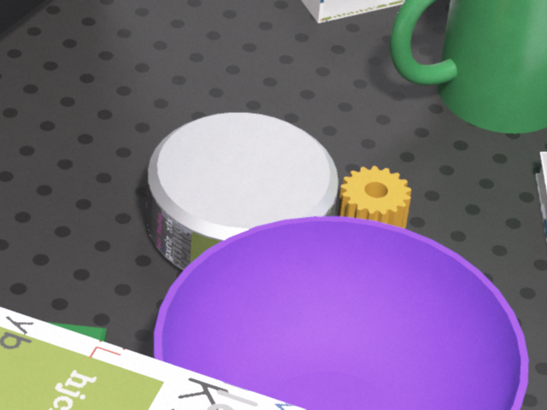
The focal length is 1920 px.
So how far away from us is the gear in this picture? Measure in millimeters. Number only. 885
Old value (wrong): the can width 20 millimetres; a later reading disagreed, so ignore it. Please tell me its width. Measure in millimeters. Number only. 85
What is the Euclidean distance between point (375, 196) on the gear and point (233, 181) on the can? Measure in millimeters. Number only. 75
